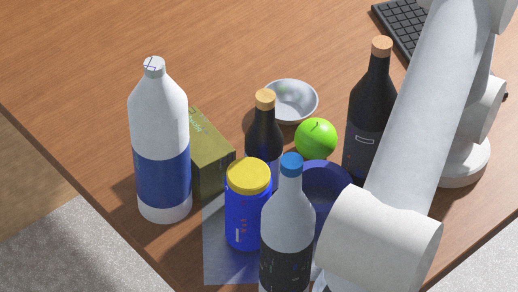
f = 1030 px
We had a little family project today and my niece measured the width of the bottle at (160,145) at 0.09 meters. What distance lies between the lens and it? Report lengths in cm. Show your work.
Physical size: about 9.0 cm (as stated)
Edges: (131, 143), (189, 136)
Size in the image = sqrt((189 - 131)^2 + (143 - 136)^2) = 58 px
Distance = focal length * physical size / size in the image = 1030 * 9.0 / 58 = 159.8 cm
